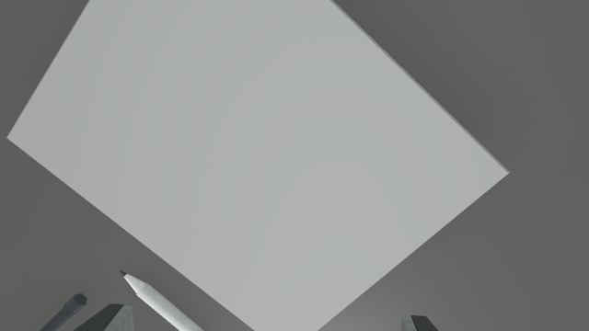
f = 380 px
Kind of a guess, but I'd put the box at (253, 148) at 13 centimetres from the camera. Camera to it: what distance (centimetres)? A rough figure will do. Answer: 16 centimetres
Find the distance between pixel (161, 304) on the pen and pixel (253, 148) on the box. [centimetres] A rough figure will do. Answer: 13 centimetres
